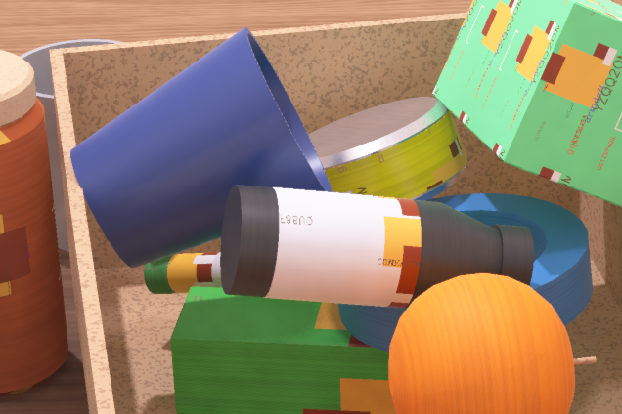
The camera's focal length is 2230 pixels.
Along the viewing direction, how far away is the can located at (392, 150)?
98.8 centimeters
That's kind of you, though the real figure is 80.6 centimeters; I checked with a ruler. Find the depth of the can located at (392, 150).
80.6 centimeters
